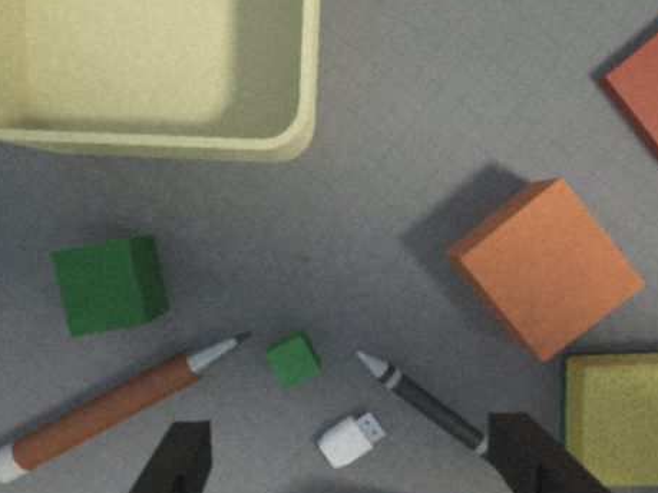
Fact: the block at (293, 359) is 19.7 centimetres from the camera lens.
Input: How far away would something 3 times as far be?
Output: 59.1 centimetres
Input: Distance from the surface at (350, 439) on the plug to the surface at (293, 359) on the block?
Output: about 3.9 centimetres
